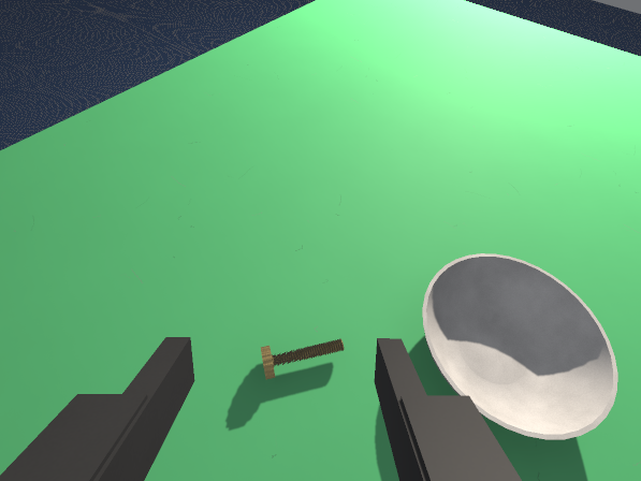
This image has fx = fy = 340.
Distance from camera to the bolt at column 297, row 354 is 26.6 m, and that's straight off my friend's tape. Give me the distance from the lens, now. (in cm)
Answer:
It looks closer to 26.6 centimeters, so I'd double-check that 26.6 m.
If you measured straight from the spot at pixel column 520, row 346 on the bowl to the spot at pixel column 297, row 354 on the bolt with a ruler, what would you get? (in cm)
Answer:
Approx. 19 centimeters
